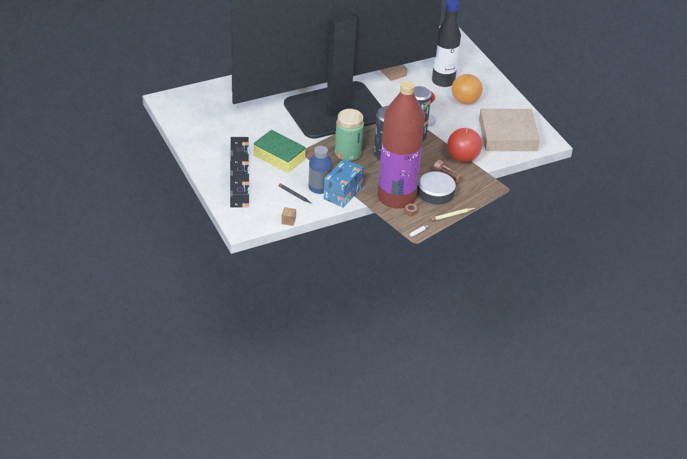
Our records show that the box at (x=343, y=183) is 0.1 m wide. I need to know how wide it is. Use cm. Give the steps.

Real size ≈ 10.0 cm (as stated)
Answer: 10.0 cm
